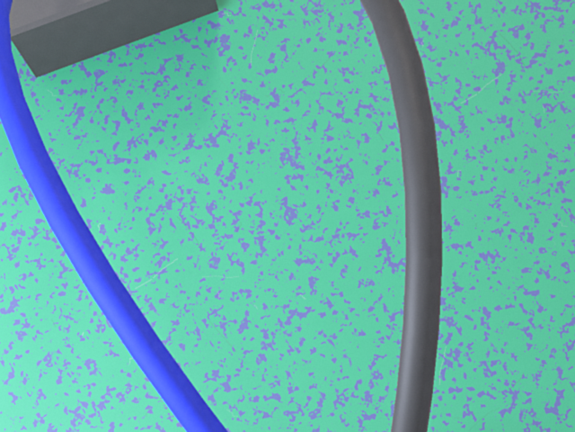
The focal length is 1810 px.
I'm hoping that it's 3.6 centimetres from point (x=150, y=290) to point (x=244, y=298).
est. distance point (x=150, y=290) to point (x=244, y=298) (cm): 4.1
